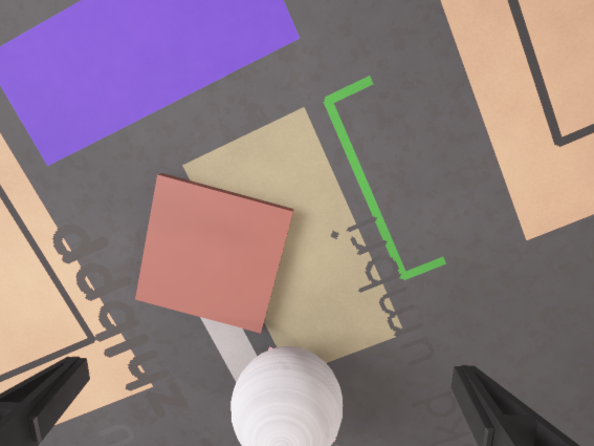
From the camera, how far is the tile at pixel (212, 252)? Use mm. 154 mm.
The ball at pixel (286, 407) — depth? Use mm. 132 mm.
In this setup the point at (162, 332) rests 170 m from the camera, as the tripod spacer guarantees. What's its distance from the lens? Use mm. It looks closer to 169 mm, so I'd double-check that 170 m.
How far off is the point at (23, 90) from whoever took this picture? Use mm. 148 mm.
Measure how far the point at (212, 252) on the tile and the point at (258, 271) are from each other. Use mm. 18 mm.
